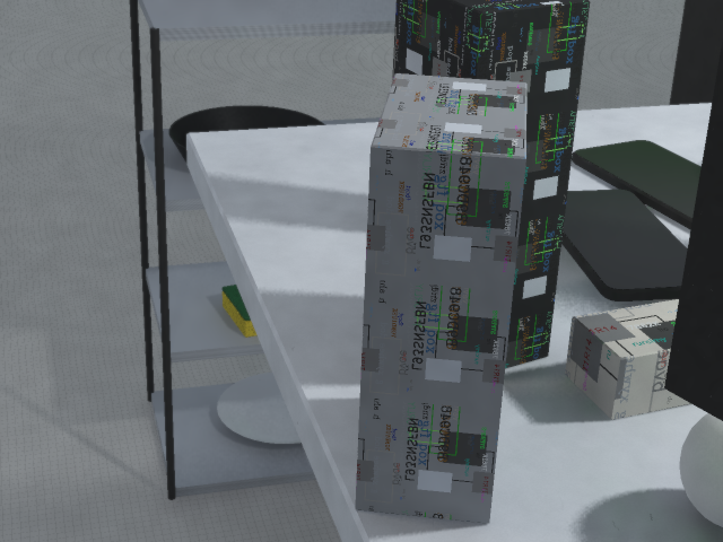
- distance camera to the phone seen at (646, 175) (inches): 36
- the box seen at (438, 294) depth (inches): 20
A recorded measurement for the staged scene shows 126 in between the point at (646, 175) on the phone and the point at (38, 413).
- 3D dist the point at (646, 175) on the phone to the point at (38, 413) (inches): 126
